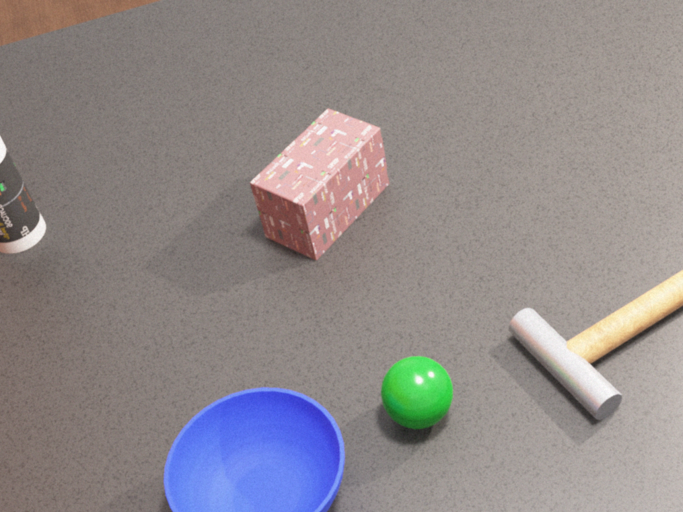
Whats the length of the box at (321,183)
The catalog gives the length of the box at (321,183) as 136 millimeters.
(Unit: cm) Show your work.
Real span: about 13.6 cm, as given
So the length is 13.6 cm.
